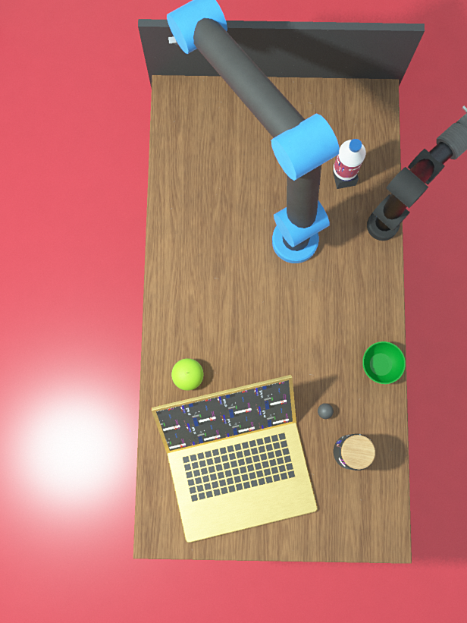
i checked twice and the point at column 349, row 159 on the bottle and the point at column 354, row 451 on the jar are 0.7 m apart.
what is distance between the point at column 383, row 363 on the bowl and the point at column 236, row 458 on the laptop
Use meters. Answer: Taking depth into account, the point at column 383, row 363 on the bowl and the point at column 236, row 458 on the laptop are 0.45 meters apart.
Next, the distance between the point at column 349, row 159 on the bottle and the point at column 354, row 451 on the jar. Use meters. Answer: Measured point to point, the point at column 349, row 159 on the bottle and the point at column 354, row 451 on the jar are 0.7 meters apart.
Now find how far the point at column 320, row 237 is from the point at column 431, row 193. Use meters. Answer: The 3D distance between the point at column 431, row 193 and the point at column 320, row 237 comes to 1.13 meters.
